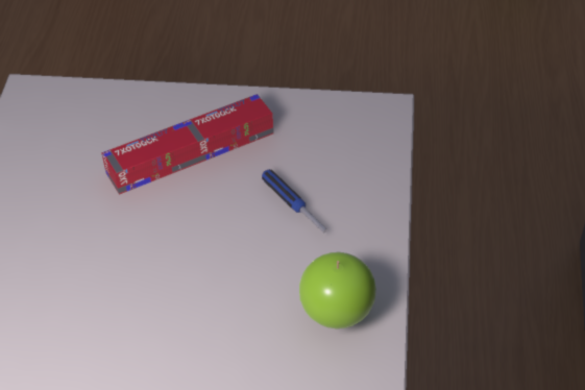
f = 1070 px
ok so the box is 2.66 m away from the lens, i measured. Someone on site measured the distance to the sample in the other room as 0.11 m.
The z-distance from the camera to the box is 2.66 m.
